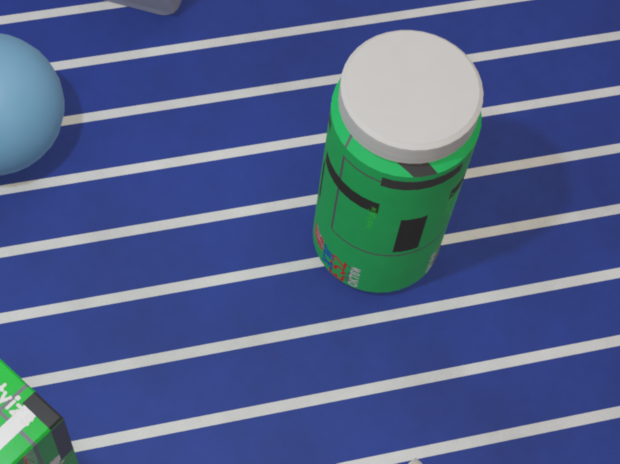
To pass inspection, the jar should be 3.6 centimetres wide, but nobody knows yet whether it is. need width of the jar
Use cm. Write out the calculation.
Depth ≈ 56.0 cm
Edge pixels: (326, 138), (461, 183)
Size in the image = √((461 - 326)² + (183 - 138)²) = 142 px
Focal length ≈ 1280 px
True size = depth · size in the image / focal length = 56.0 · 142 / 1280 = 6.2 cm
